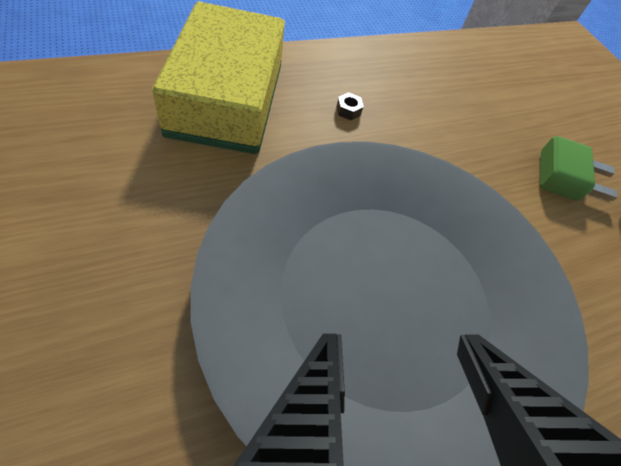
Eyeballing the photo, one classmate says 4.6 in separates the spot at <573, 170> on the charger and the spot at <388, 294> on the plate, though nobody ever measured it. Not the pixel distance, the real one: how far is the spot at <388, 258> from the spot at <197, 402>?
4.6 in
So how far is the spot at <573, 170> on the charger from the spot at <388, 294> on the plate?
6 in
